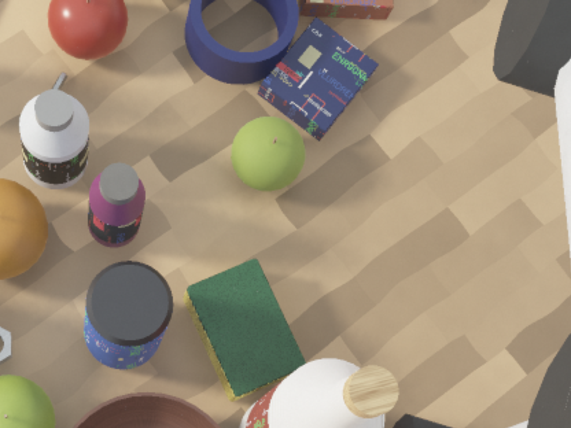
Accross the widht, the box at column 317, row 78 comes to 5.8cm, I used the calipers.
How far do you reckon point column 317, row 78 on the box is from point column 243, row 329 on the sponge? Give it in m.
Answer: 0.198 meters.
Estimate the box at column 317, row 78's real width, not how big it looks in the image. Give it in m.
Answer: 0.058 meters.
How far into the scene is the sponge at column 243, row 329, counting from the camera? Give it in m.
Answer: 0.793 meters.
